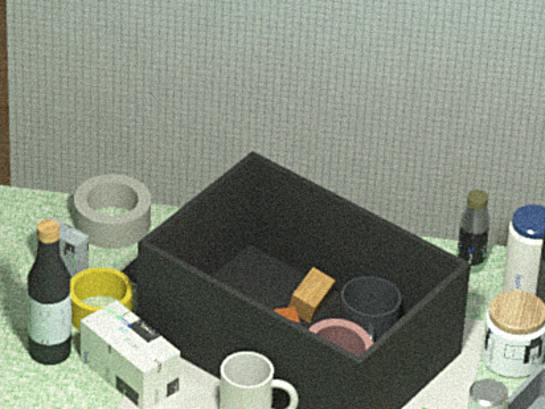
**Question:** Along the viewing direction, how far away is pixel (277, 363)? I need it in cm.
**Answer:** 407

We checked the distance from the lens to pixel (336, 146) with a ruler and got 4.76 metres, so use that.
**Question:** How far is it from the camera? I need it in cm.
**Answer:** 476

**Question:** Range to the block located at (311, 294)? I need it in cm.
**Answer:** 433

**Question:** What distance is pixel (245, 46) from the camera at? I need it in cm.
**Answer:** 466

